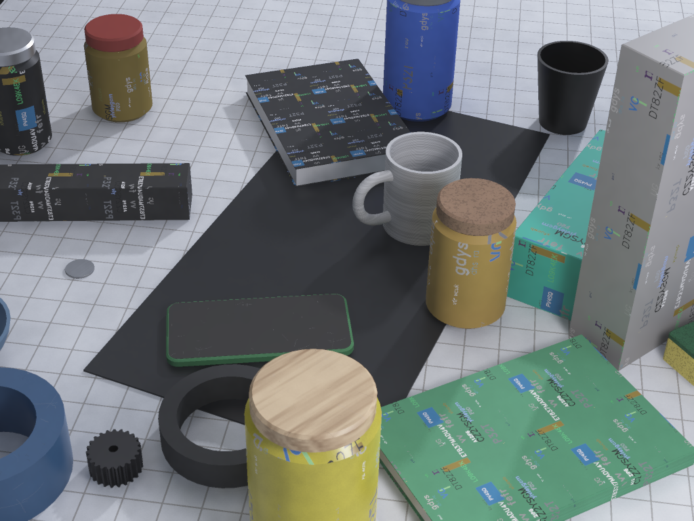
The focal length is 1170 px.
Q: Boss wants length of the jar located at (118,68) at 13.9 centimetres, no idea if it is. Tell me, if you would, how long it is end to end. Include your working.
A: Depth ≈ 119.8 cm
Edges: (112, 14), (123, 122)
Apparent span = √((123 - 112)² + (122 - 14)²) = 109 px
True span = depth × apparent span / focal length = 119.8 × 109 / 1170 = 11.2 cm
